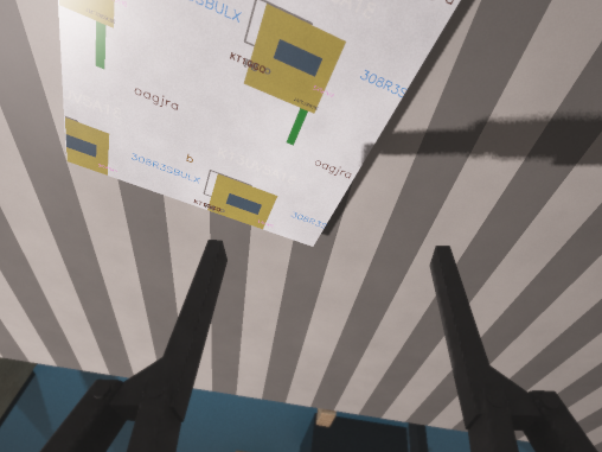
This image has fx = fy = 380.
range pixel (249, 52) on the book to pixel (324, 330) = 9.3 inches
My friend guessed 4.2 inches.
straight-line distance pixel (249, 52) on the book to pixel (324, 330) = 9.3 inches
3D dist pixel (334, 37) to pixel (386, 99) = 1.4 inches
